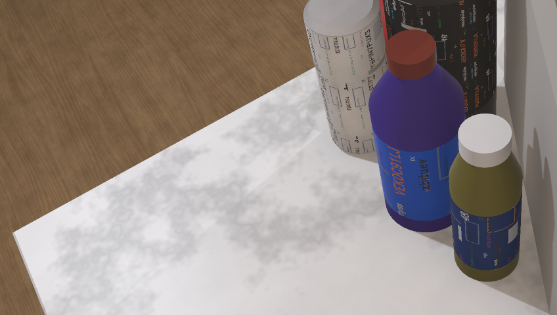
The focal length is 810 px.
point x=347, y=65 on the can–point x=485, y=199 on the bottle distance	0.143 m
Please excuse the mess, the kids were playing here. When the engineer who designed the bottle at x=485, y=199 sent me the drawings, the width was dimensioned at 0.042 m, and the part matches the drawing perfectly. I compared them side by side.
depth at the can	0.559 m
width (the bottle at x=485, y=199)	0.042 m
